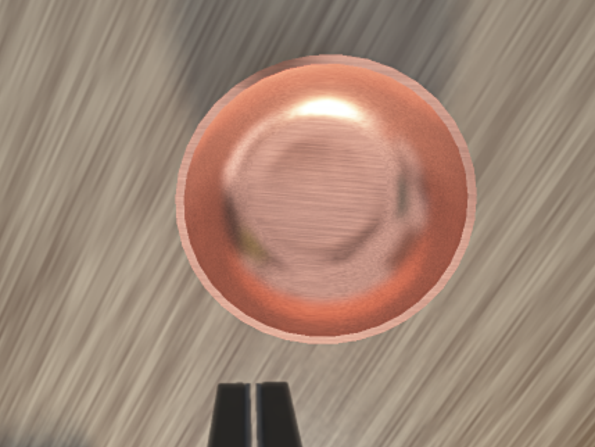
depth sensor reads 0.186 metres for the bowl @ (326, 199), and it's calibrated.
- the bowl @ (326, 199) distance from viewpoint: 0.186 metres
